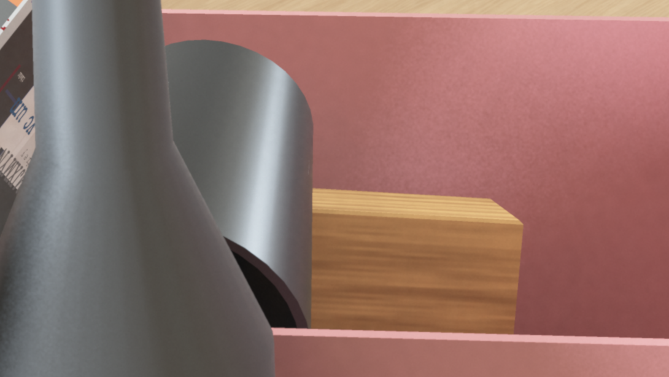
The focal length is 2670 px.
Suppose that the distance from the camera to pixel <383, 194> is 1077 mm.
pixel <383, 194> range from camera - 1077 mm
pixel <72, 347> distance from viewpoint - 775 mm
